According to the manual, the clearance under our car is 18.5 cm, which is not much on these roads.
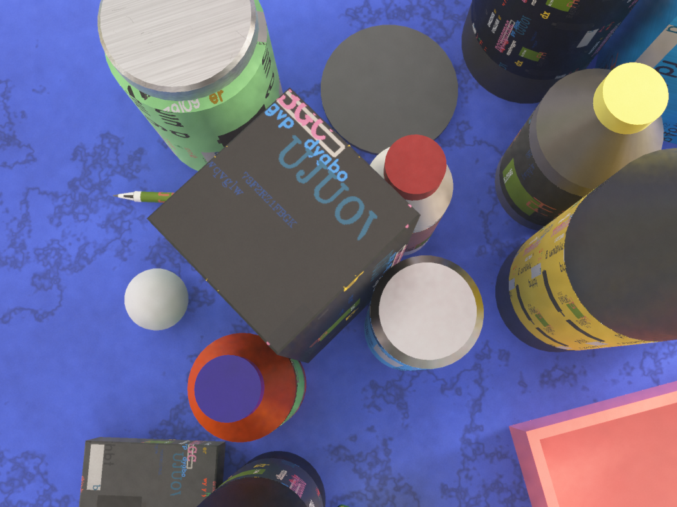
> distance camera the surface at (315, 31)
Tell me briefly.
The depth of the surface at (315, 31) is 49.2 cm.
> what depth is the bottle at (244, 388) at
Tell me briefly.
The bottle at (244, 388) sits 31.9 cm from the camera.
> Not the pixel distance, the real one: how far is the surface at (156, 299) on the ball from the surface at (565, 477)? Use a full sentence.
The surface at (156, 299) on the ball and the surface at (565, 477) are 27.4 cm apart.
